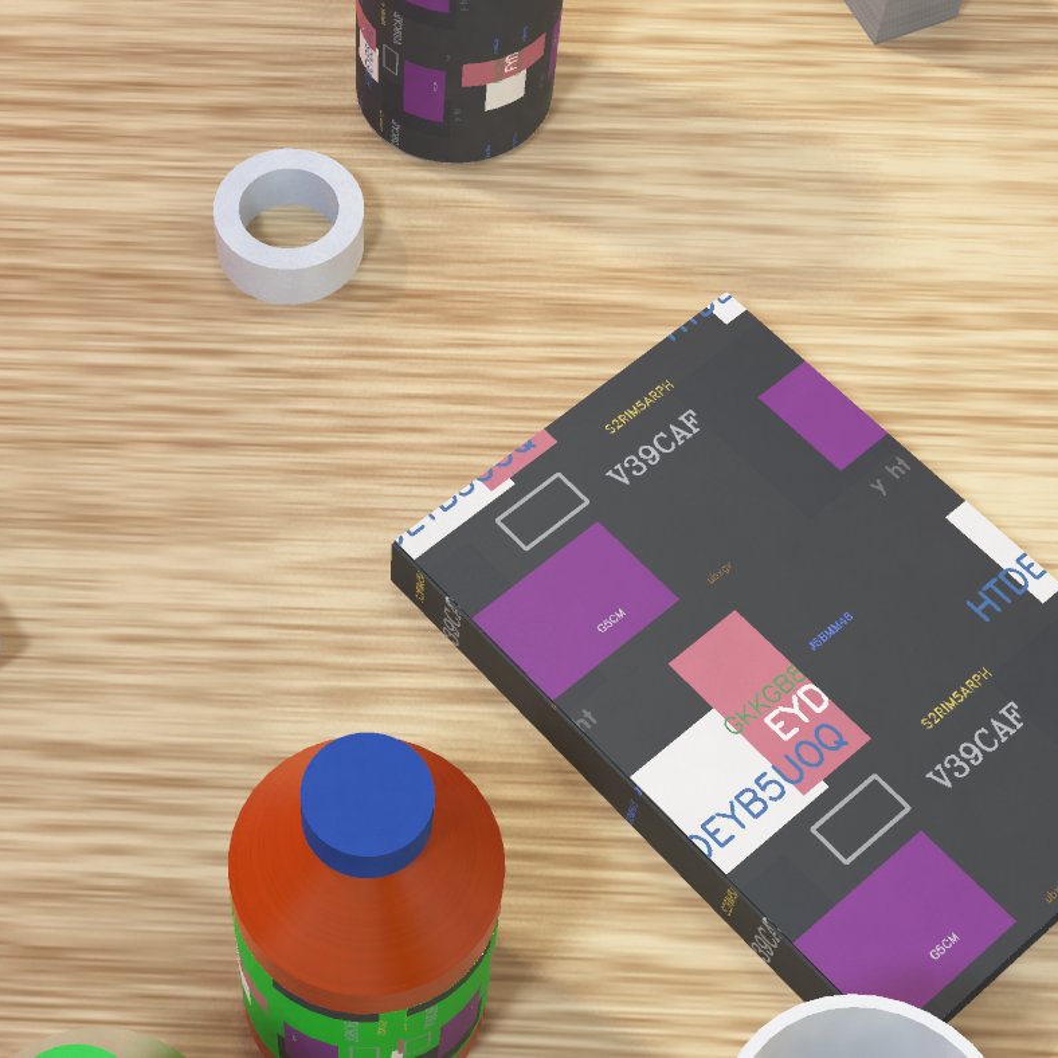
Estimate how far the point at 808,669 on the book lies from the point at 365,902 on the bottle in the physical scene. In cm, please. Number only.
18.6
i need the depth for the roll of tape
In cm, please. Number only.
76.2
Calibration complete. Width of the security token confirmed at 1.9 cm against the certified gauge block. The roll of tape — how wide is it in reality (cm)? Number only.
4.7
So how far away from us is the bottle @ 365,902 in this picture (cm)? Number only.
53
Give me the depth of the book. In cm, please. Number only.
65.8
